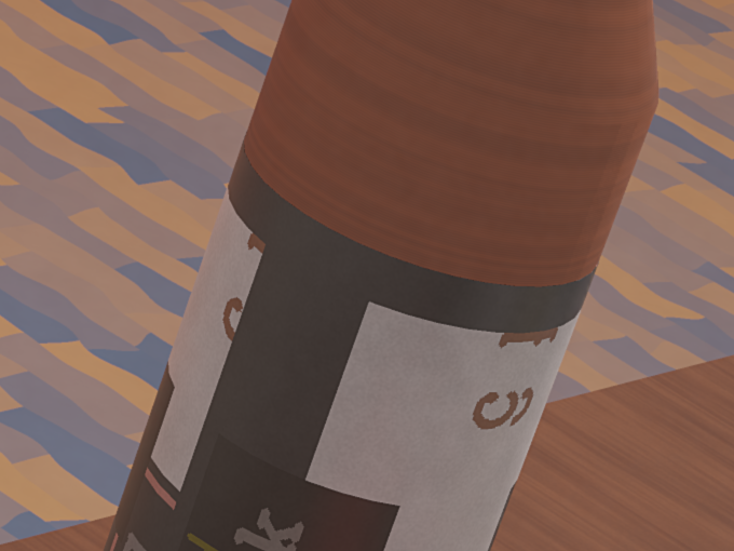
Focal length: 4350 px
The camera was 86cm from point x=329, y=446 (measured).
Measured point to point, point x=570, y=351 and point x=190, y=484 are 226cm apart.
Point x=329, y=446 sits 86cm from the camera.
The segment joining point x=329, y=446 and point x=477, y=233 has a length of 5.4cm.
